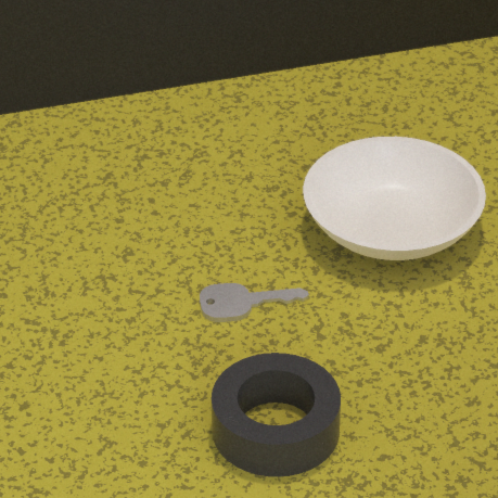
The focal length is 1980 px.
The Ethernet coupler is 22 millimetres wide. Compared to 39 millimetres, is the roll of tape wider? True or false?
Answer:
true
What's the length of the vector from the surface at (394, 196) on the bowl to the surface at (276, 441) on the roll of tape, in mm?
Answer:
approx. 184 millimetres
